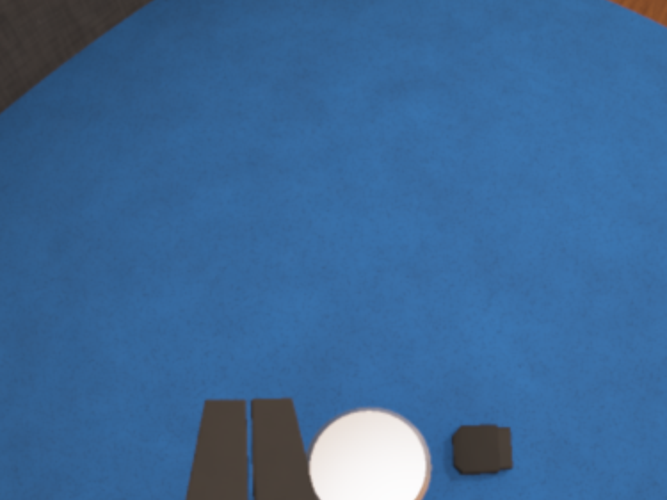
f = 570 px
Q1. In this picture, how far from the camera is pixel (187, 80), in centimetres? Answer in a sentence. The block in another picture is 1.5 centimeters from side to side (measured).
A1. In camera coordinates, pixel (187, 80) has a depth of 68.4 centimeters.

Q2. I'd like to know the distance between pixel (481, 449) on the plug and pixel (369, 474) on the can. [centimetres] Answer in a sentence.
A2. As the crow flies, pixel (481, 449) on the plug to pixel (369, 474) on the can is 13.7 centimeters.

